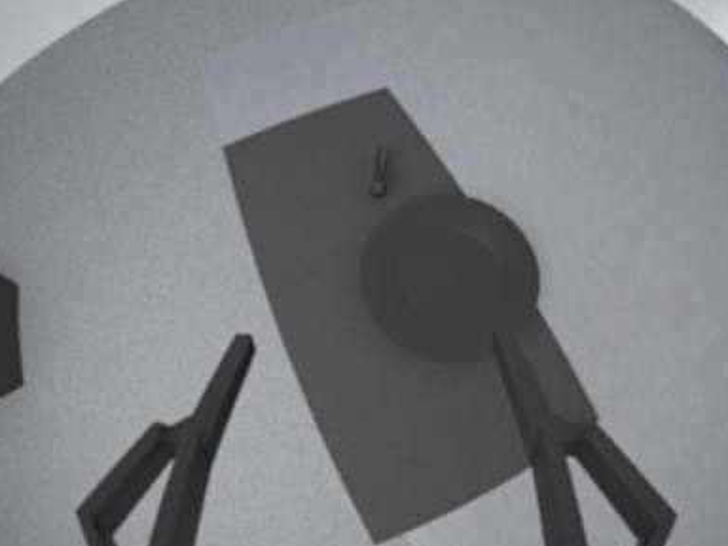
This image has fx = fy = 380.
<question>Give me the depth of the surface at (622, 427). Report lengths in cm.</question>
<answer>around 31 centimeters</answer>
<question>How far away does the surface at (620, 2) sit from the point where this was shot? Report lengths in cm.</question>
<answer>around 65.6 centimeters</answer>
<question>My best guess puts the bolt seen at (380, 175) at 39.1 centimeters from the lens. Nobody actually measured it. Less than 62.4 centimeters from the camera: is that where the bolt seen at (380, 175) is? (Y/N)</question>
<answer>Y</answer>
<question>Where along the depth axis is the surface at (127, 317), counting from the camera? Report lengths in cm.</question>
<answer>around 134 centimeters</answer>
